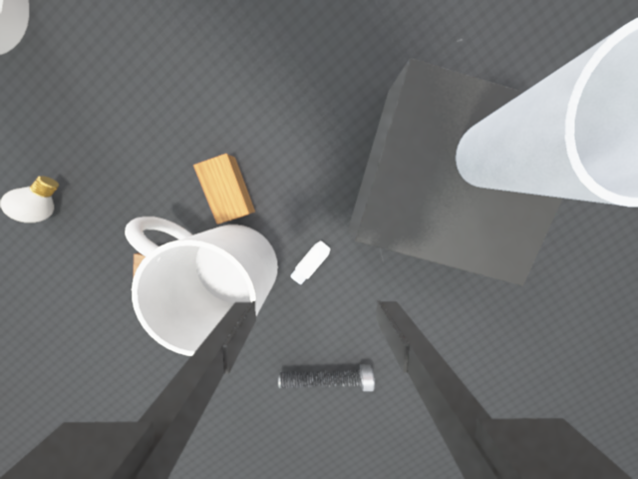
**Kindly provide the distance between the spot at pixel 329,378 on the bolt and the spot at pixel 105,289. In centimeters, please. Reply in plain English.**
Close to 25.5 cm.

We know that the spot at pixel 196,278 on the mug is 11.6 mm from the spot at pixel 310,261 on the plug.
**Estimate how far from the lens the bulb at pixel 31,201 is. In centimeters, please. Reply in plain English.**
Close to 21 cm.

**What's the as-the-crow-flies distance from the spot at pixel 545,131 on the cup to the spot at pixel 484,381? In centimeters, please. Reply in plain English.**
28.4 cm

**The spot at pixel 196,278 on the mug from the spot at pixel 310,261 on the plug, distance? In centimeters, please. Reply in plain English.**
That 11.6 mm doesn't fit this picture. I'd estimate 11.6 cm.

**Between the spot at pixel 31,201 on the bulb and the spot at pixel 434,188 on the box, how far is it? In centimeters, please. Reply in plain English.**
It comes to 34.3 cm.

